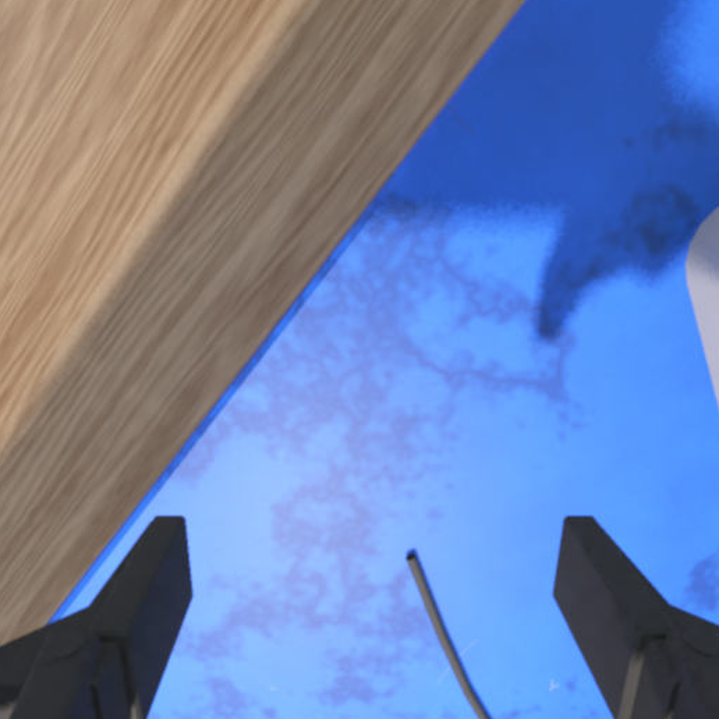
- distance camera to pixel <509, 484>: 174 mm
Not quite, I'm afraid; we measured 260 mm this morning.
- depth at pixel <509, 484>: 260 mm
